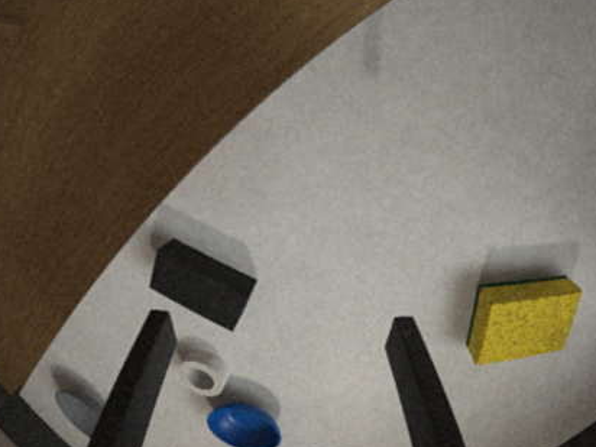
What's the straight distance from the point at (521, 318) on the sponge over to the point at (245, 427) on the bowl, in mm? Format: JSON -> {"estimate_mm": 322}
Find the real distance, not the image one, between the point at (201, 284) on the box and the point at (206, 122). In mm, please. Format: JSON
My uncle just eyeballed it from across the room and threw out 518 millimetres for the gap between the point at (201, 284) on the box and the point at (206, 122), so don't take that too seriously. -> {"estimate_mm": 939}
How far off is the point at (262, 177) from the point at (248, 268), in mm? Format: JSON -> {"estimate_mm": 78}
